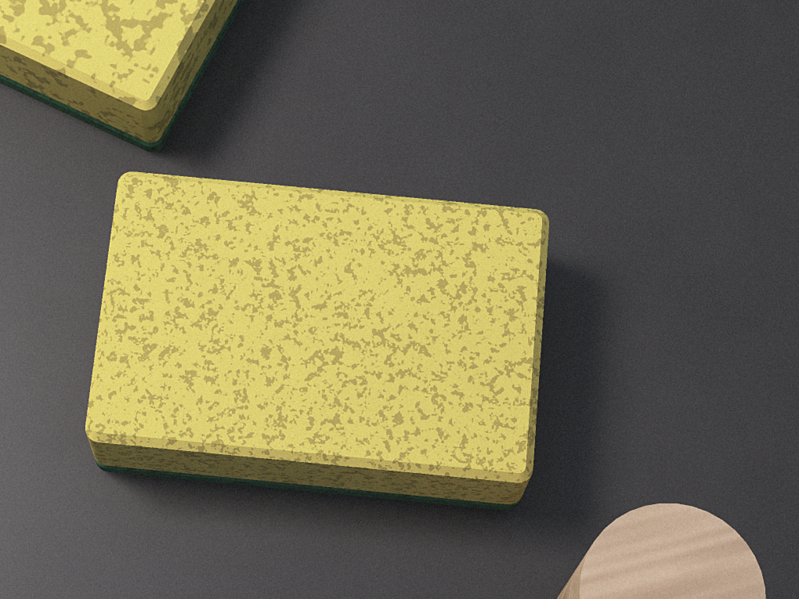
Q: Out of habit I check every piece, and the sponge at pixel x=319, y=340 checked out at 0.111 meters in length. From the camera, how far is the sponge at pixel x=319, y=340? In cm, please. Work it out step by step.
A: True size ≈ 11.1 cm (as stated)
Endpoints: (100, 320), (539, 361)
Size in pixels = sqrt((539 - 100)^2 + (361 - 320)^2) = 441 px
Focal length ≈ 2160 px
Depth = focal length * true size / size in pixels = 2160 * 11.1 / 441 = 54.4 cm
